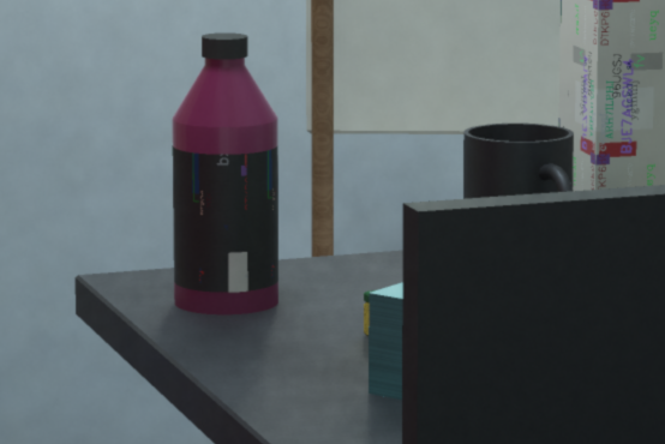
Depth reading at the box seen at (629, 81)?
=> About 6.3 ft.
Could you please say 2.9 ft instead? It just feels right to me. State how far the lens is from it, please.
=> About 6.3 ft.
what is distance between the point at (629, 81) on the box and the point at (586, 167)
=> About 0.2 ft.
